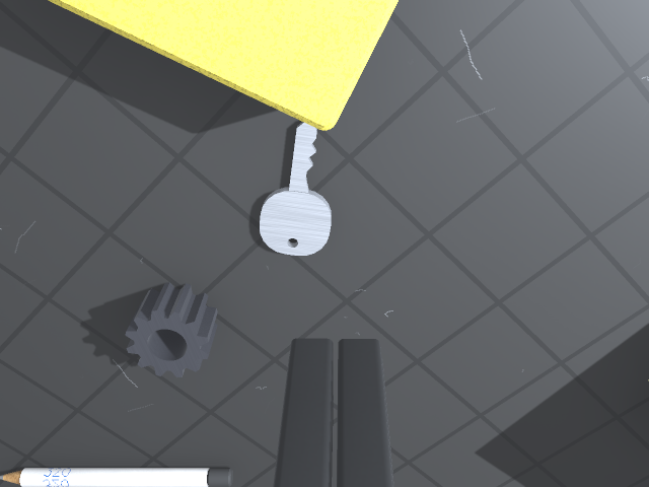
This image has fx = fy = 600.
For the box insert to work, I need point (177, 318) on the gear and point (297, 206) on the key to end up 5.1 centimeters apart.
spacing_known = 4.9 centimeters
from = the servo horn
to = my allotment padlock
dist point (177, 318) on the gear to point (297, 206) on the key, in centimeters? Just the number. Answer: 6.1
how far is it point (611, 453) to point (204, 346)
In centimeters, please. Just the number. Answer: 19.3
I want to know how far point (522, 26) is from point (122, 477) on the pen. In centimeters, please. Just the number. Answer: 25.5
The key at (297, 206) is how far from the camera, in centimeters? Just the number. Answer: 21.8
